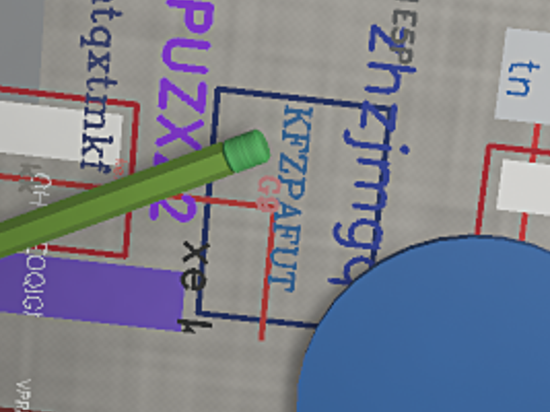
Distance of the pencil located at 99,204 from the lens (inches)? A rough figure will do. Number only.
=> 11
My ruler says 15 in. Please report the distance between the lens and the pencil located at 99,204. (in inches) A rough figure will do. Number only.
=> 15
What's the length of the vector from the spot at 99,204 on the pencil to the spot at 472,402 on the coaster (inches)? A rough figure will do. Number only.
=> 6
